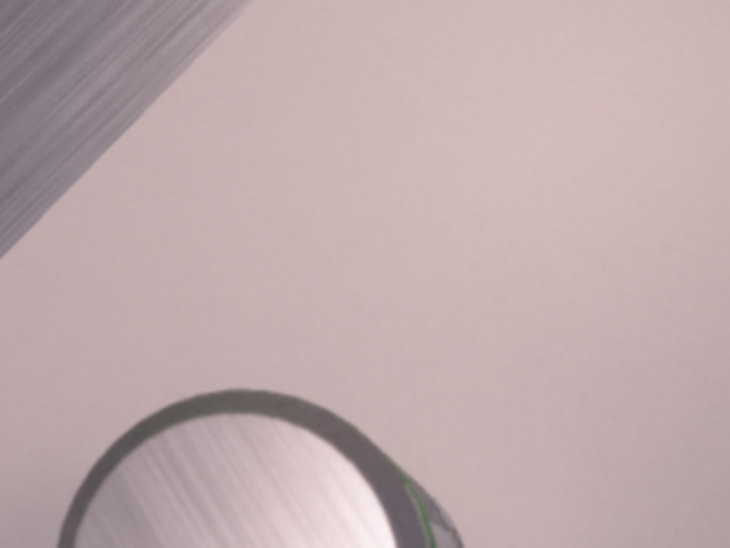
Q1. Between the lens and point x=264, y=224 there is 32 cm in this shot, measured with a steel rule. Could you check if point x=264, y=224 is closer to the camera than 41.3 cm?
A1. yes

